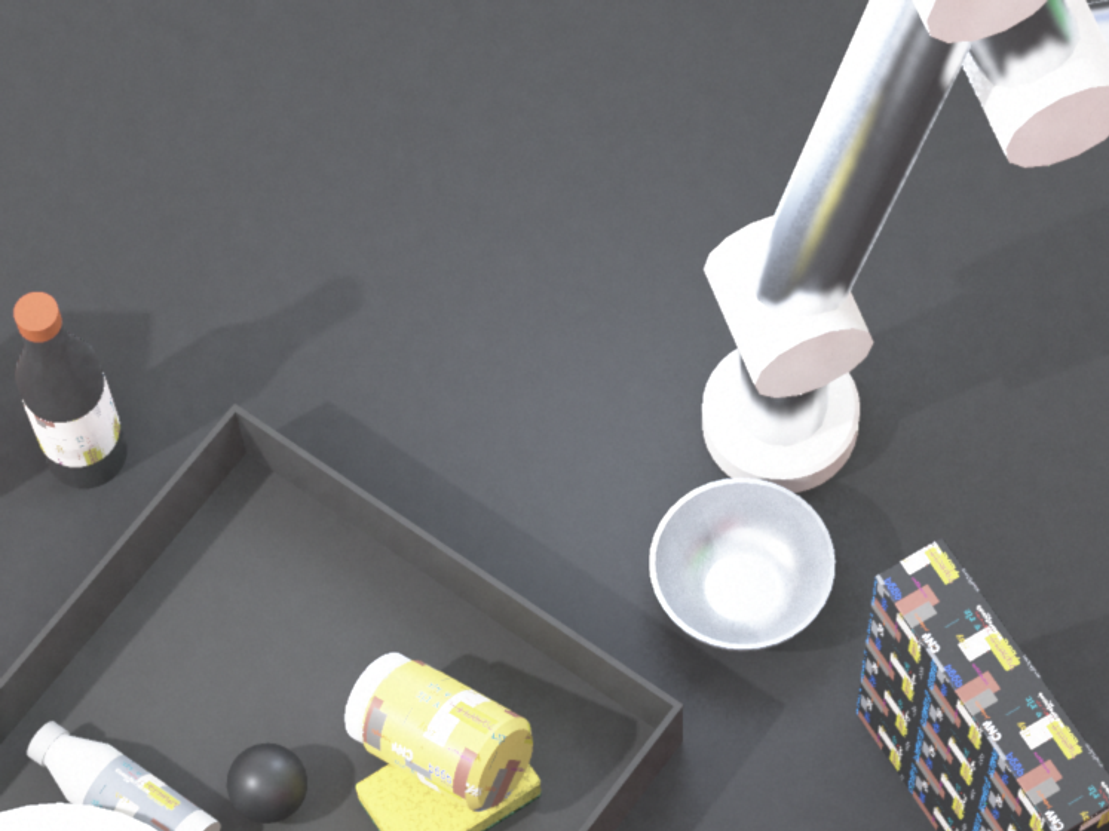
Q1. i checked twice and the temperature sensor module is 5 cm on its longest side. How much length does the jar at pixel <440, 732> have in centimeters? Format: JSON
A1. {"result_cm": 13}

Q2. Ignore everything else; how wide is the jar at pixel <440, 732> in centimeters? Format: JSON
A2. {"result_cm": 7}

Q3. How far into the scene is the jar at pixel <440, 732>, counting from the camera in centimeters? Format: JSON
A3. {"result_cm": 244}

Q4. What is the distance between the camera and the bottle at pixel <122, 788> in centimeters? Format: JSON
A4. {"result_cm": 247}

